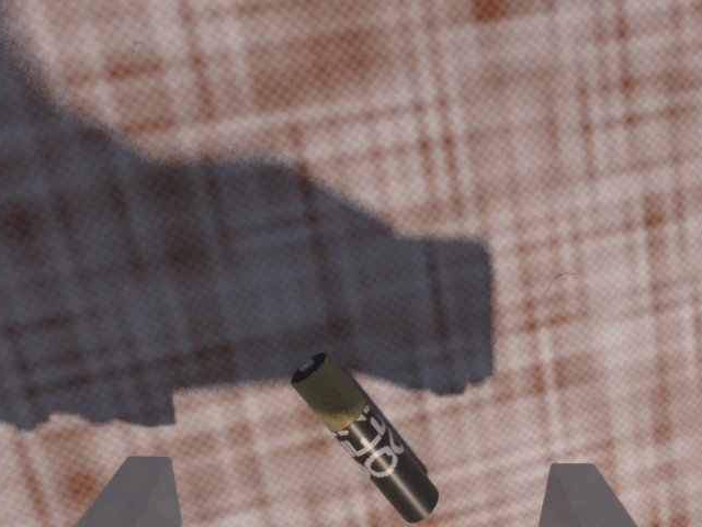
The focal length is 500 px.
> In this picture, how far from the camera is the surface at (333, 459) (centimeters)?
approximately 11.9 cm
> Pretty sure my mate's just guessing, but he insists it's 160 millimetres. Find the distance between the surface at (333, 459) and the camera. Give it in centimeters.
approximately 11.9 cm
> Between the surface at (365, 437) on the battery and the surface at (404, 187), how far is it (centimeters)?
approximately 5.6 cm
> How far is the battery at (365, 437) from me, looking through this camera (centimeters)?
approximately 10.8 cm
